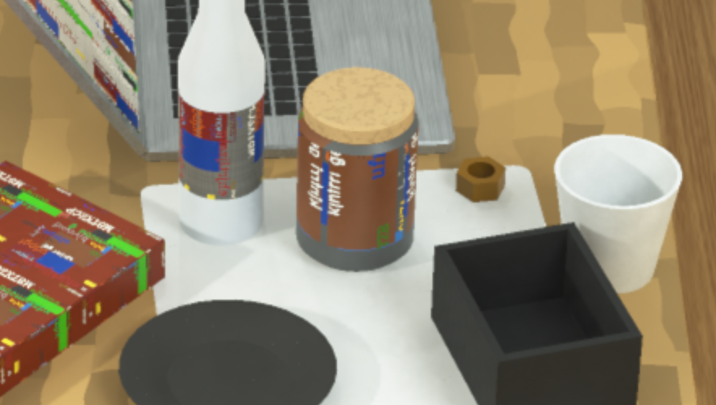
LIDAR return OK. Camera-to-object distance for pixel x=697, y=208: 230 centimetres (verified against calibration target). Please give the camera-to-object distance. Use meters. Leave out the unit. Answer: 2.3
